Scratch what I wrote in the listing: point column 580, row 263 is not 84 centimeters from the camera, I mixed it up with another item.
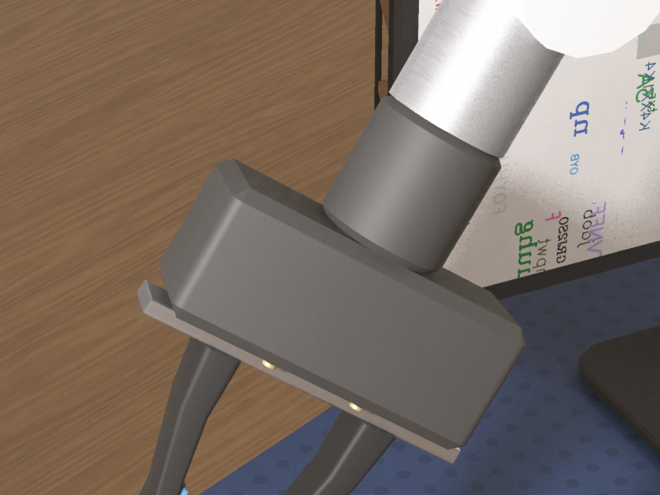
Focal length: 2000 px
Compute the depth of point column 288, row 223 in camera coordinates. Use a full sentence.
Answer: The camera depth at point column 288, row 223 is 63.8 centimeters.
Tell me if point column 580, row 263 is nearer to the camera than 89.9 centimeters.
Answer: No
